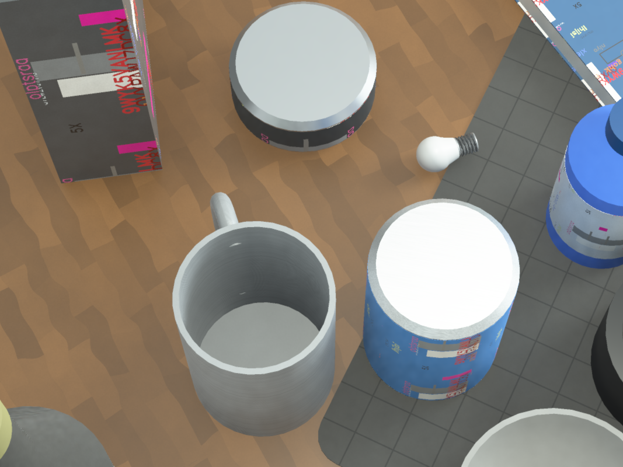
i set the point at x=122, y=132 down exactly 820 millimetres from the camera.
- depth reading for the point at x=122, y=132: 820 millimetres.
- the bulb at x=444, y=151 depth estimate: 851 millimetres.
